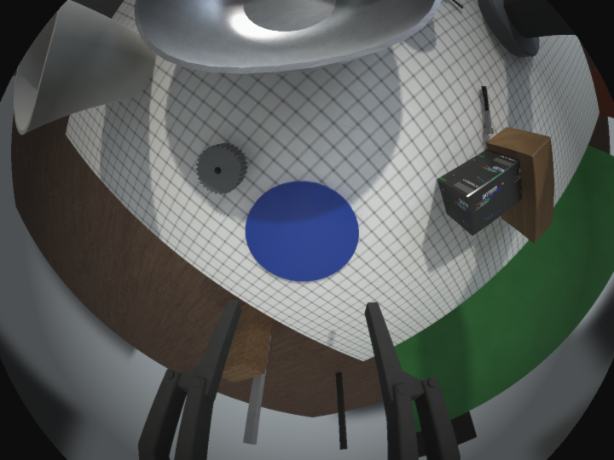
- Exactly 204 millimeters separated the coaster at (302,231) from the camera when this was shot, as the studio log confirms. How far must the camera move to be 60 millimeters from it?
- 144 millimeters
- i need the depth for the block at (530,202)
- 120 millimeters
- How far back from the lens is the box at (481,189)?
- 129 millimeters
